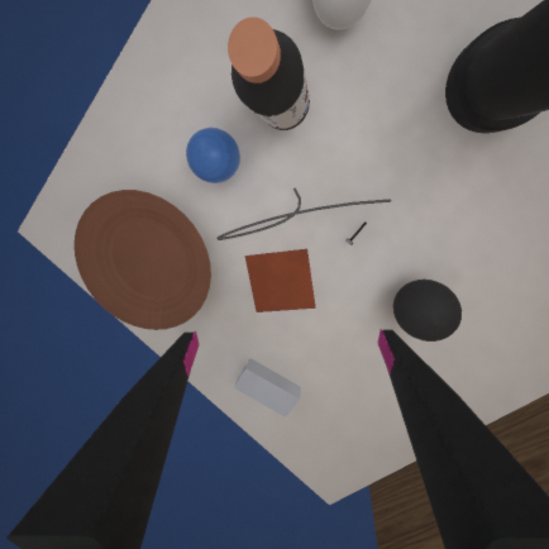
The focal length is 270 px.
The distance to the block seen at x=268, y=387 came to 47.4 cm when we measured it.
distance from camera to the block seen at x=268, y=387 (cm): 47.4
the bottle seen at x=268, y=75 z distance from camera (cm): 19
